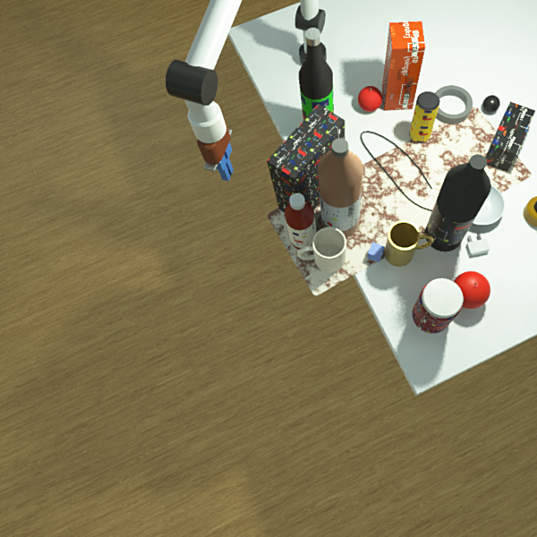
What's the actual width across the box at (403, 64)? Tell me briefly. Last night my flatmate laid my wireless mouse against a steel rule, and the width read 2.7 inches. Around 3.2 inches across.
